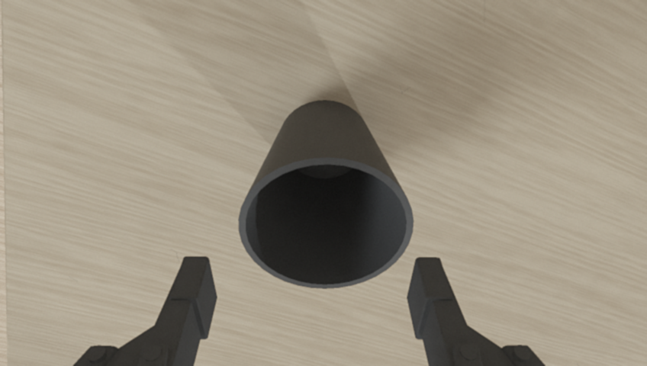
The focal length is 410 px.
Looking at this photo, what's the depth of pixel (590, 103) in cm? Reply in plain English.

Measured from the camera, pixel (590, 103) is 22.2cm away.

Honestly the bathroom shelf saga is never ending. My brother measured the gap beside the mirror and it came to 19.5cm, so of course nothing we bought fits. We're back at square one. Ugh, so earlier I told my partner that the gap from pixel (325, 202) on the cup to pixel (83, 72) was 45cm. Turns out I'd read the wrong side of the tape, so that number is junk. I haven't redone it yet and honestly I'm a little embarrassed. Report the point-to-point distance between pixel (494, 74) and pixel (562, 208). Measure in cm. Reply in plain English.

From pixel (494, 74) to pixel (562, 208) it is 11.2cm.

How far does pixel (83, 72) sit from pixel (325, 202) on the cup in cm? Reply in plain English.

The segment joining pixel (325, 202) on the cup and pixel (83, 72) has a length of 14.3cm.

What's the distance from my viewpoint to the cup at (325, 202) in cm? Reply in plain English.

The camera is separated from the cup at (325, 202) by 23.1cm.

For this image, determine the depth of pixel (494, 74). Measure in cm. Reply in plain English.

The distance from the camera to pixel (494, 74) is 21.2cm.

